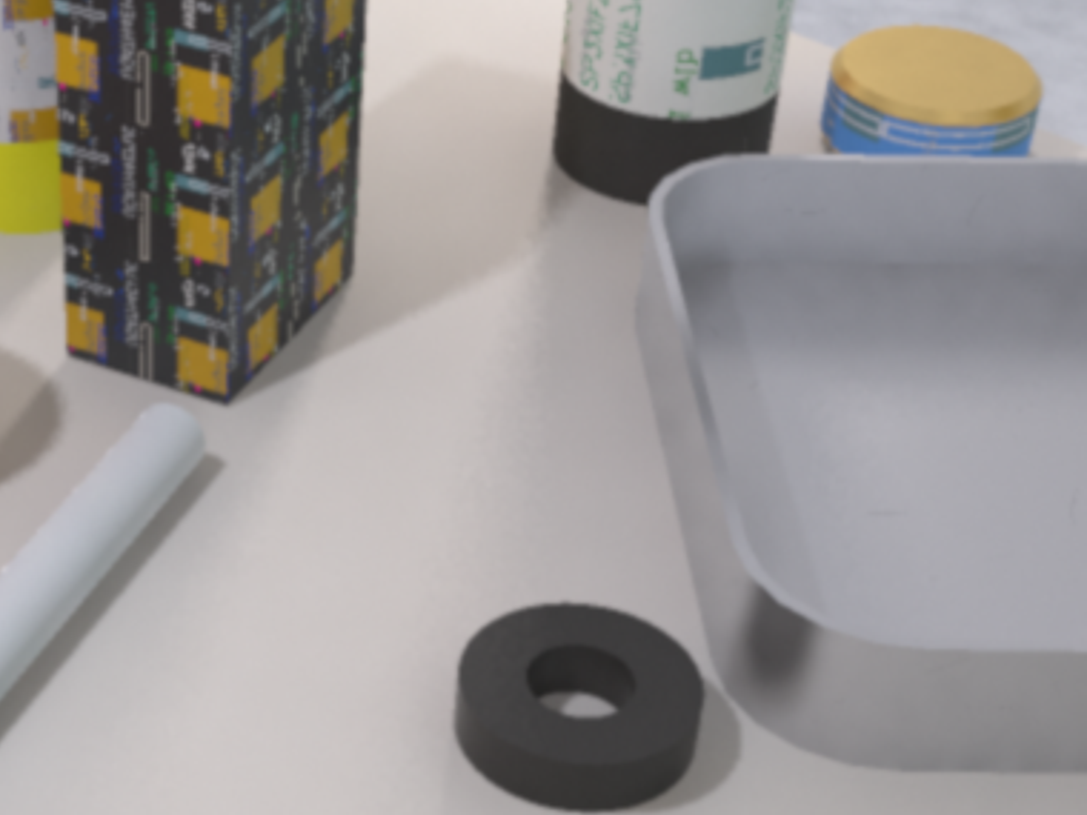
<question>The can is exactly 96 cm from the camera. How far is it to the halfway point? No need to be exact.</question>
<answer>That would be 48 cm.</answer>
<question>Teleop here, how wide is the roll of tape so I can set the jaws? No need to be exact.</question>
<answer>7 cm wide.</answer>
